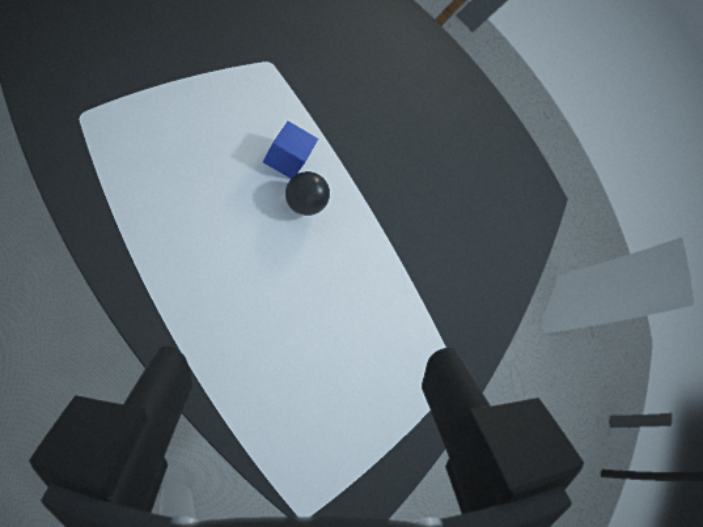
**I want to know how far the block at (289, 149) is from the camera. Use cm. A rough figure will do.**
27 cm

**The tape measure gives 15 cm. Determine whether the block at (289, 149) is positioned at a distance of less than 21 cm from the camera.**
yep

